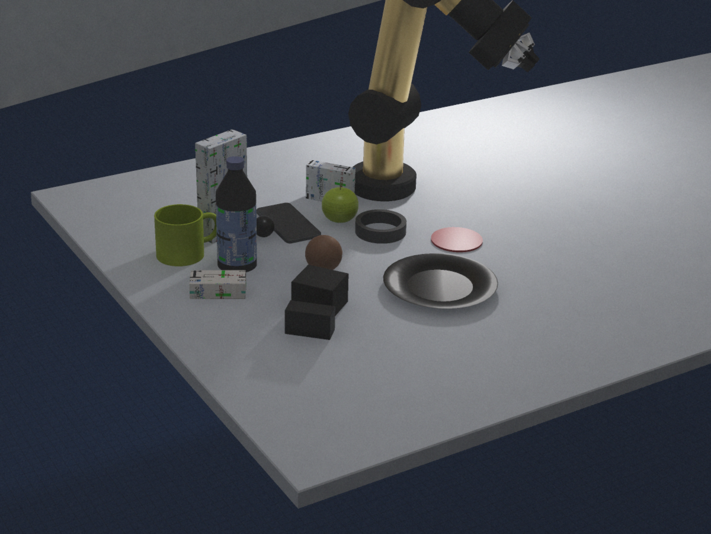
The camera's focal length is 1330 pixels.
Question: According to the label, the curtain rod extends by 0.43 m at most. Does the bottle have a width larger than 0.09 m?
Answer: No

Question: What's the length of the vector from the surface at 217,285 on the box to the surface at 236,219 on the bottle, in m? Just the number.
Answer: 0.12

